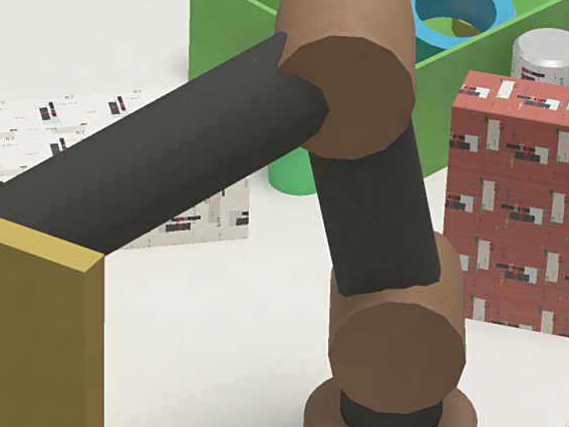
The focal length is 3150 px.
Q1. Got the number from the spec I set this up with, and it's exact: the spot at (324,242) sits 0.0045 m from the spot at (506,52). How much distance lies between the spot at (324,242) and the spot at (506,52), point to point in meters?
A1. It looks closer to 0.26 m, so I'd double-check that 0.0045 m.

